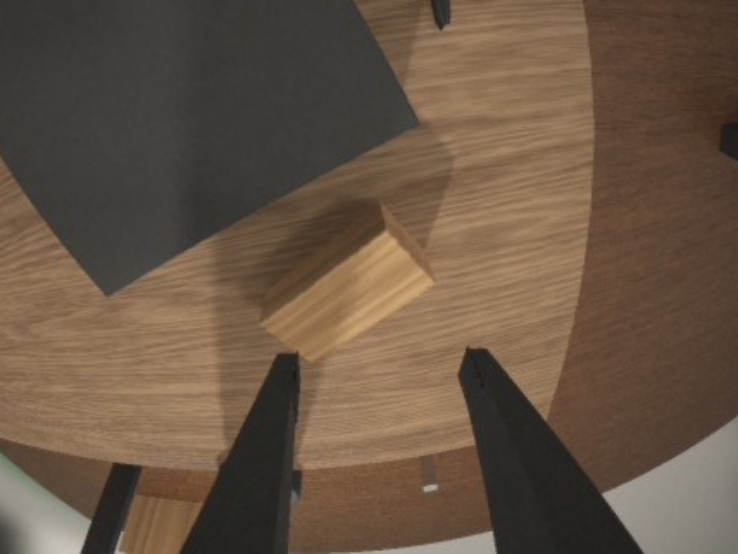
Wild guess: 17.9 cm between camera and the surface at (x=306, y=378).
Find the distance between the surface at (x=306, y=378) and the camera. 25.6 cm
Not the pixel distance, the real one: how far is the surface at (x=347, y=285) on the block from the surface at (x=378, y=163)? 5.9 cm
